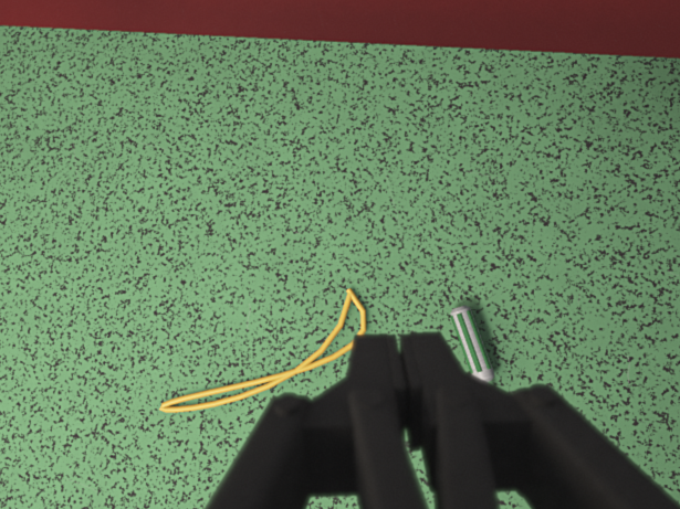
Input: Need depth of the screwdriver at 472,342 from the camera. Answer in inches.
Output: 14.2 inches
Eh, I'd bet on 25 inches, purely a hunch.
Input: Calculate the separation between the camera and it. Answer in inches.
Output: 14.2 inches
